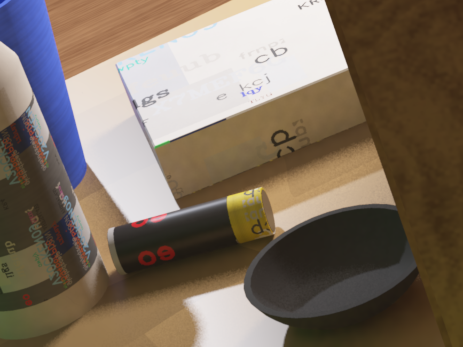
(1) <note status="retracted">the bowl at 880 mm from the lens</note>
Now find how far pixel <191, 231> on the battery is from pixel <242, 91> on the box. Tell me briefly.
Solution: ~94 mm
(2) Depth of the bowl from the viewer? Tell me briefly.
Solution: Approximately 1078 mm.
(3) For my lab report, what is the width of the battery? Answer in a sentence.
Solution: It's about 21 mm across.
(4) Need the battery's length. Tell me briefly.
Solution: Somewhere around 72 mm.
